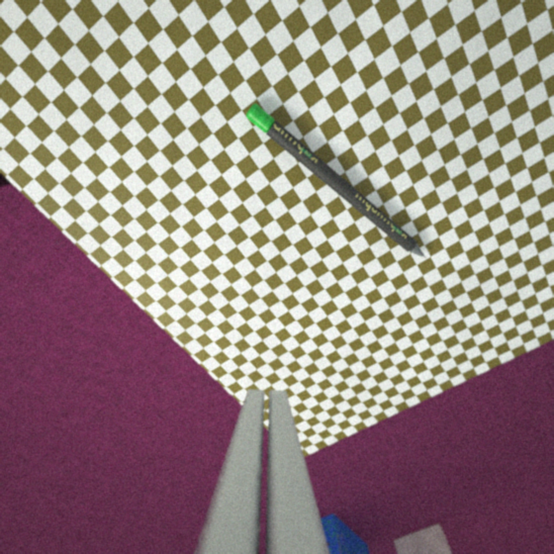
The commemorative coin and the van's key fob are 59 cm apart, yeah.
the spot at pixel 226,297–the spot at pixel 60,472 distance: 179.6 cm
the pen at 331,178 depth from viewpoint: 19.5 cm
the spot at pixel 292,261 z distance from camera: 22.7 cm
